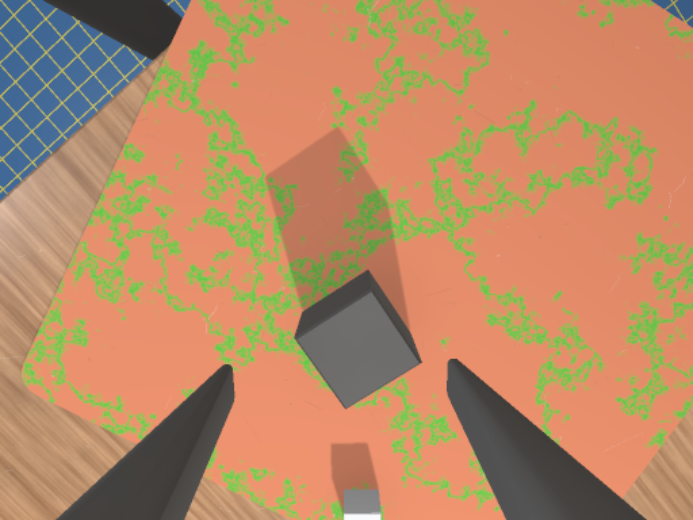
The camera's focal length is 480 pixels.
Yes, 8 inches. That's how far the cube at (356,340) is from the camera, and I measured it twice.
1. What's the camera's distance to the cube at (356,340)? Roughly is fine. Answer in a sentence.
You said it's 8 inches.
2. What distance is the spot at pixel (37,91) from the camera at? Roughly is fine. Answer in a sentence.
That's 34 inches.
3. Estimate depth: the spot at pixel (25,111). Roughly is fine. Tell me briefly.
Depth: 35 inches.
